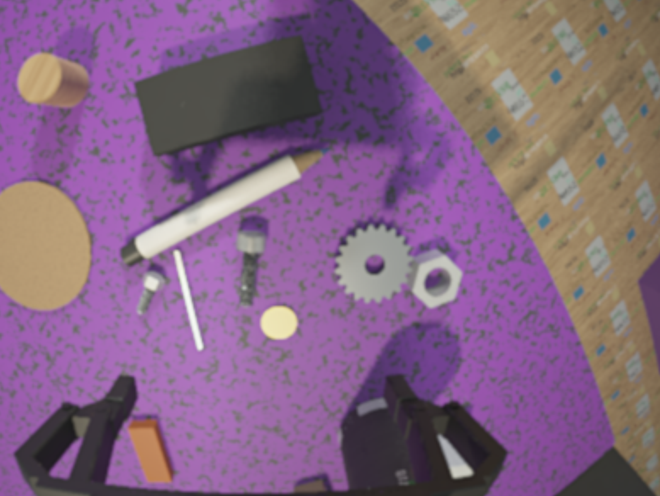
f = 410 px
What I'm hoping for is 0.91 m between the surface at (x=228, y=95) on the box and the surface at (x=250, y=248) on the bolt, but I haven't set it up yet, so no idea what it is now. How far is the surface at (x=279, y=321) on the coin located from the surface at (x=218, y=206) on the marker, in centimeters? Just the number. 9.1
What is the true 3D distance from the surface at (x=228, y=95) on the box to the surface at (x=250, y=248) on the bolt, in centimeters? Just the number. 9.2
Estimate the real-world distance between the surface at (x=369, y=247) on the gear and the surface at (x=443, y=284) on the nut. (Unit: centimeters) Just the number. 6.2
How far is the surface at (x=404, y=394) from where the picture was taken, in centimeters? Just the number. 15.6
